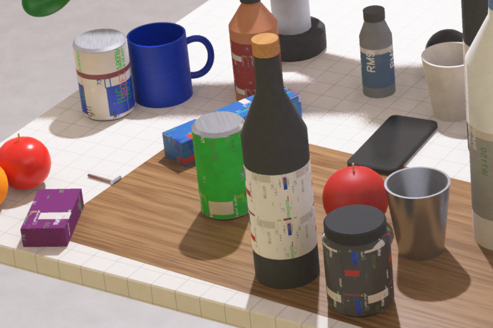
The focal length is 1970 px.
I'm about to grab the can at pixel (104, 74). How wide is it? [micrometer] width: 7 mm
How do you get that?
7 mm can't be right, so I'll go by the picture.
Distance from the camera ≈ 267.5 cm
Edge pixels: (77, 78), (130, 71)
Apparent size = √((130 − 77)² + (78 − 71)²) = 53 px
Real size = distance from the camera × apparent size / focal length = 267.5 × 53 / 1970 = 7.2 cm
